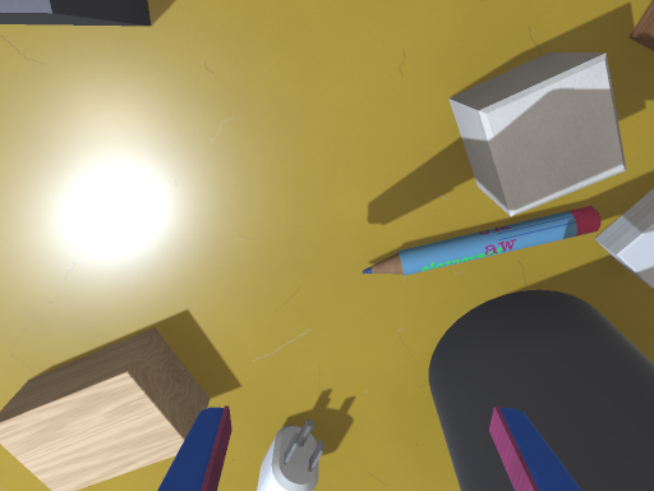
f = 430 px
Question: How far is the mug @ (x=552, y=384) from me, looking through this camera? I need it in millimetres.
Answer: 144 millimeters

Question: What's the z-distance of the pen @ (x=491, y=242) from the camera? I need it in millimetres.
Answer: 171 millimeters

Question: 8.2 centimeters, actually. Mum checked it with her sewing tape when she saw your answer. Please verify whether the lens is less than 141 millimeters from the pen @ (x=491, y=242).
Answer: yep

